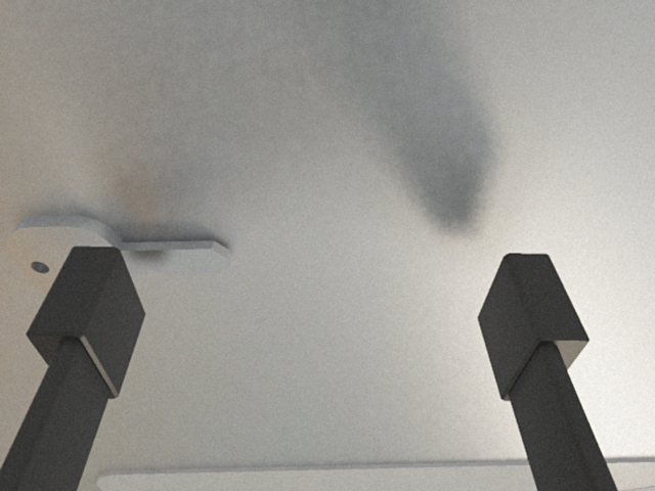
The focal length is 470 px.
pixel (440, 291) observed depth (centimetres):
11.7
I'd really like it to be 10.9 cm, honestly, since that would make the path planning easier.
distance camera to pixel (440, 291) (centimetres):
11.7
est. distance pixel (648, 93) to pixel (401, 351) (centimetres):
8.6
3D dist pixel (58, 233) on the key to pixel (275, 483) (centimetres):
15
